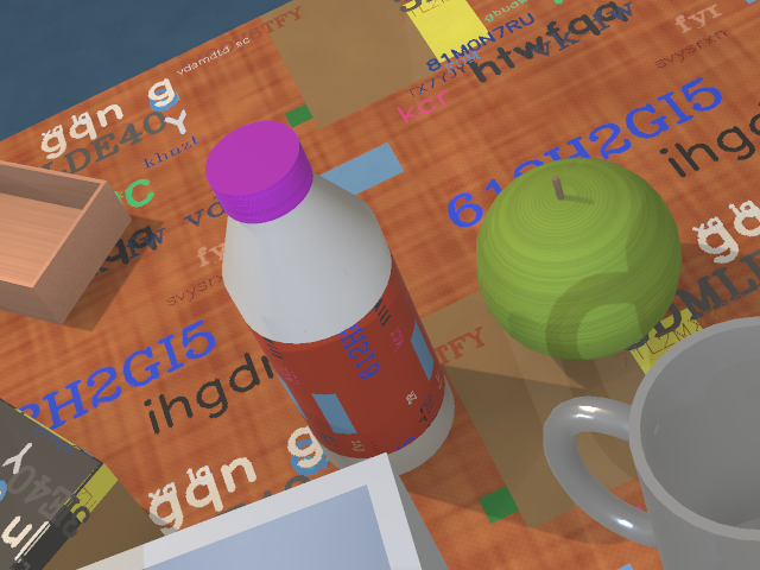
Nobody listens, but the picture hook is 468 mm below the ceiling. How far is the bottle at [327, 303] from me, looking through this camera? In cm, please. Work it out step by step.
Actual size: about 5.2 cm
Endpoints: (253, 334), (395, 263)
Size in the image = sqrt((395 - 253)^2 + (334 - 263)^2) = 159 px
Focal length: about 1380 px
Distance from the camera = focal length * actual size / size in the image = 1380 * 5.2 / 159 = 45.1 cm
